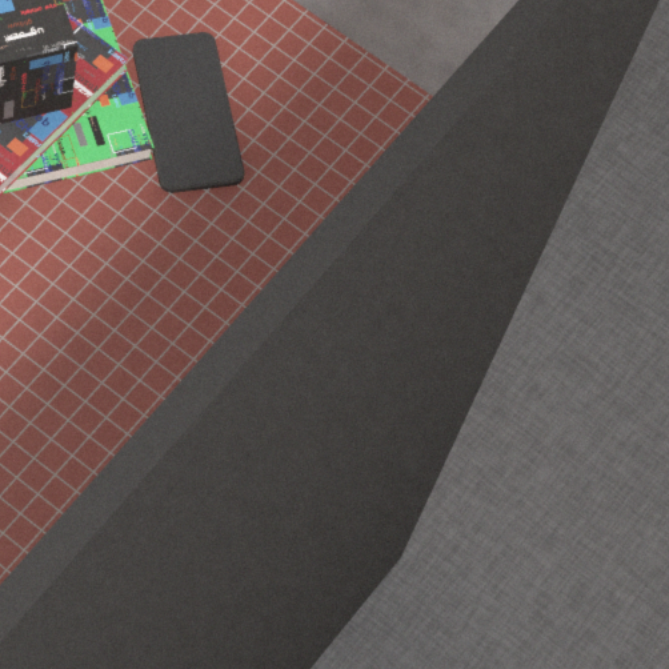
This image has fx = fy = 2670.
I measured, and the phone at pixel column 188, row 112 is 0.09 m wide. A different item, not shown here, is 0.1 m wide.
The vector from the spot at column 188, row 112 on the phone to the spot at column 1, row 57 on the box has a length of 0.27 m.
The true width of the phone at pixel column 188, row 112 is 0.09 m.
